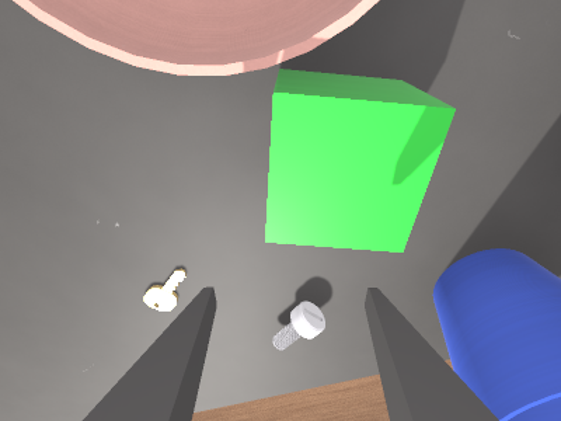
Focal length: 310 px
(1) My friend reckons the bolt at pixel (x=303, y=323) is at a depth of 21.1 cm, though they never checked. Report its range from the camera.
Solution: About 19.2 cm.
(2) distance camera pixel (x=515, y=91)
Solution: About 13.9 cm.
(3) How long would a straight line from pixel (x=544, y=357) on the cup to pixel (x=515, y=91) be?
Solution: About 11.3 cm.
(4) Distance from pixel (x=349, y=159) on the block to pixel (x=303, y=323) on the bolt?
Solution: About 12.7 cm.
